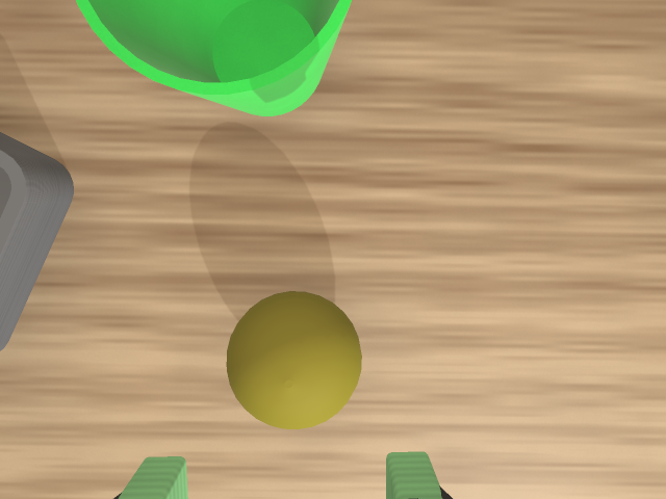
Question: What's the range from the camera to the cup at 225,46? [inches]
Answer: 8.3 inches.

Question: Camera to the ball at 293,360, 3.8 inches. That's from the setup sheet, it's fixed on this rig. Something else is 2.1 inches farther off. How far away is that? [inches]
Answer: 5.9 inches.

